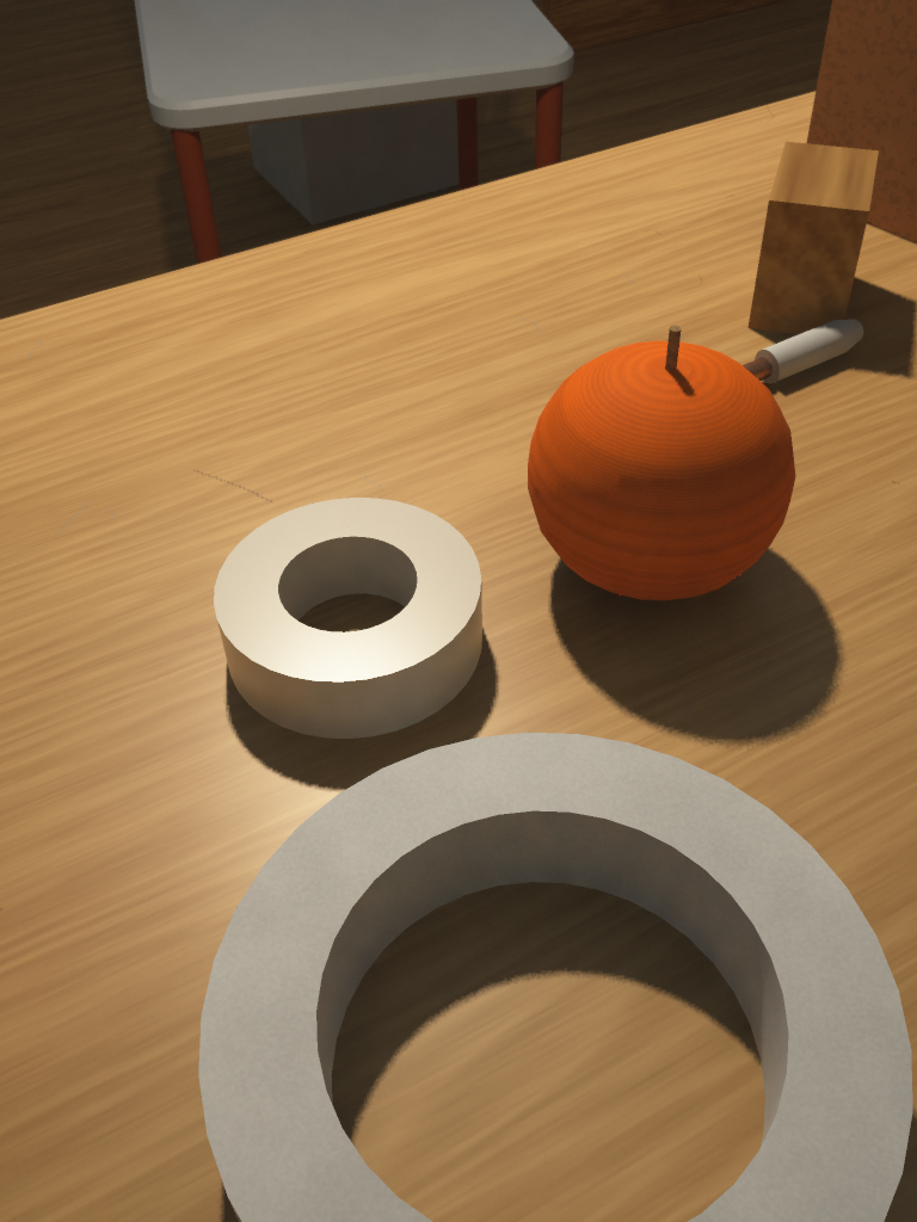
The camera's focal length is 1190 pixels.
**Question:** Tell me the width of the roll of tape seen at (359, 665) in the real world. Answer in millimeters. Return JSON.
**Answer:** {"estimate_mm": 59}

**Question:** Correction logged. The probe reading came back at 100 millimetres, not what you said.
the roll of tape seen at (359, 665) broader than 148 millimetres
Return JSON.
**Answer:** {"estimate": false}

